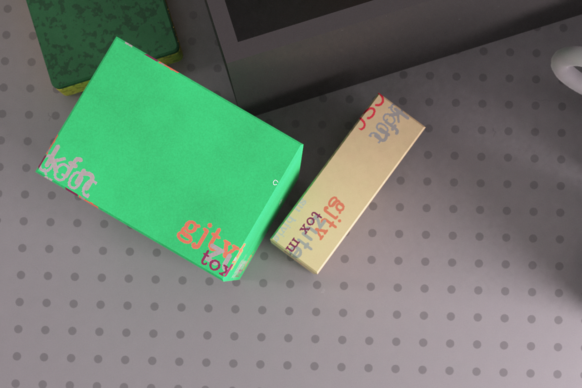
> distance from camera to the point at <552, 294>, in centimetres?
62.6cm
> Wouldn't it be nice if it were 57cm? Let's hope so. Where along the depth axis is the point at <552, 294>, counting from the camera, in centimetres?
62.6cm
